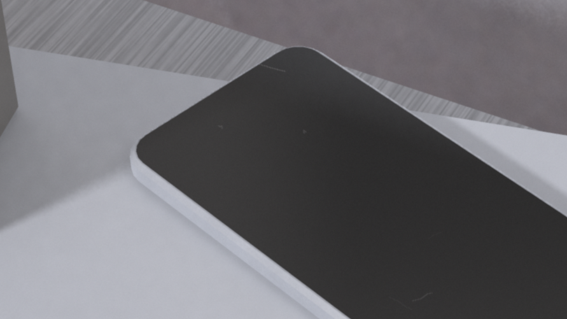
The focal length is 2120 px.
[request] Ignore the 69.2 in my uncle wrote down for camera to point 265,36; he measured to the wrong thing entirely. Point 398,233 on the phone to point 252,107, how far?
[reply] 2.8 in
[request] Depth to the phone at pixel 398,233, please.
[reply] 24.1 in
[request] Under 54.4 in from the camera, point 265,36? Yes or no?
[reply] Yes
